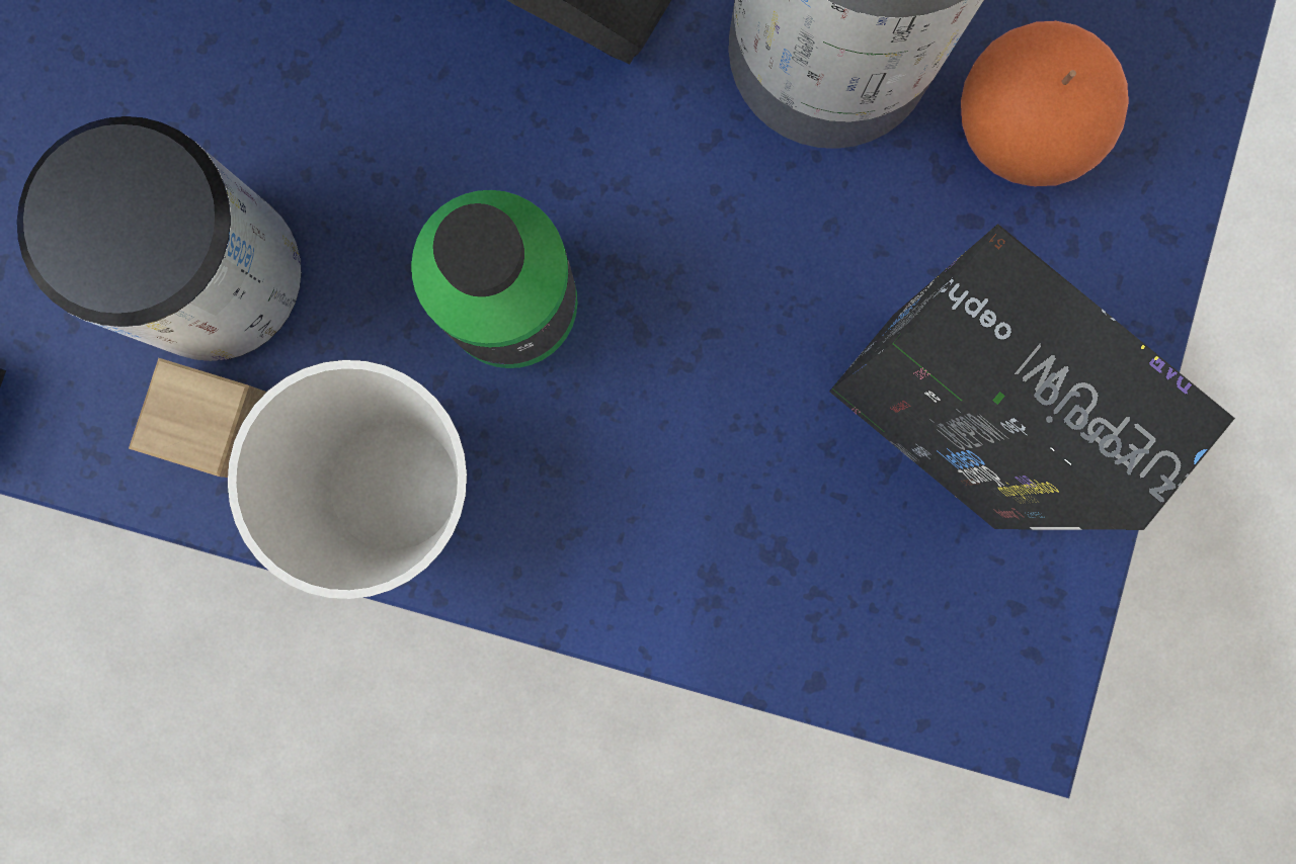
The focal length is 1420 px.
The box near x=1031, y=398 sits 0.415 metres from the camera.
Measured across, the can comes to 0.069 metres.
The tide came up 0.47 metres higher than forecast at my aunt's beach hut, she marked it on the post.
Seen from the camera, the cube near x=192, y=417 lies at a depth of 0.558 metres.
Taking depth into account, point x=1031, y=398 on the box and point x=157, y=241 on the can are 0.296 metres apart.
